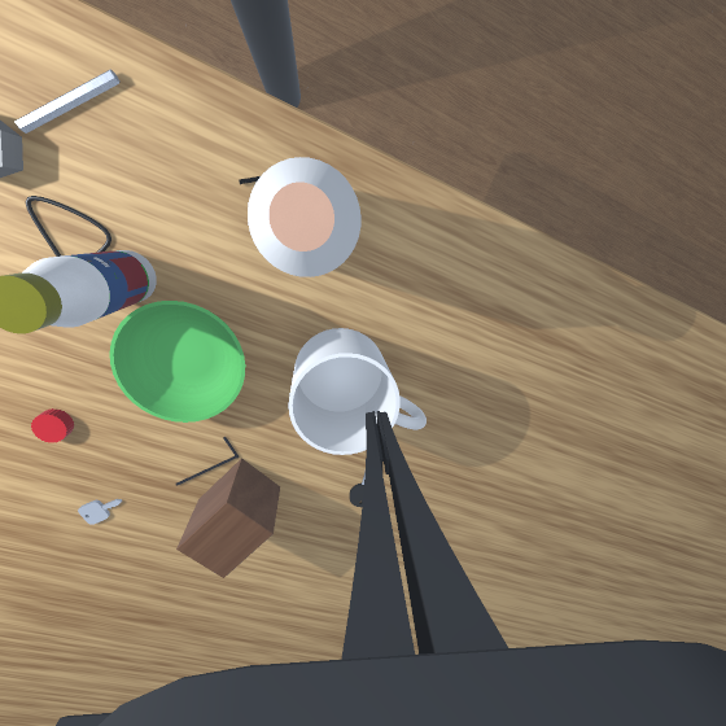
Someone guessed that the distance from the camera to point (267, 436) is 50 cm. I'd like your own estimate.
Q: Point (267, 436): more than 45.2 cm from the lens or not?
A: Nope.
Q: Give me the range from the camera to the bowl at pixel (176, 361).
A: About 34 cm.
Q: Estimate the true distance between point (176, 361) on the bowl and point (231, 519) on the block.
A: About 14.4 cm.
